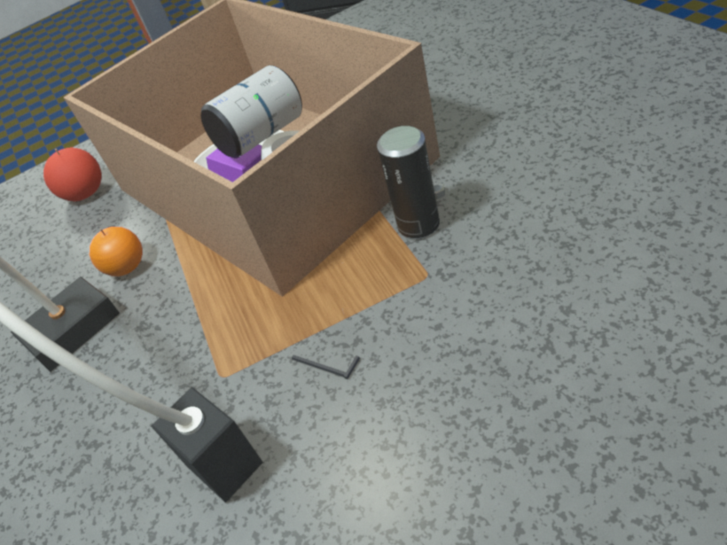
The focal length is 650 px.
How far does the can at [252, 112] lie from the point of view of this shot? 0.772 metres
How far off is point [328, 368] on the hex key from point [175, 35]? 0.589 metres
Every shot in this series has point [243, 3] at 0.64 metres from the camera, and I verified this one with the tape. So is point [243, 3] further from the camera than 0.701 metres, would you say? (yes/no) no
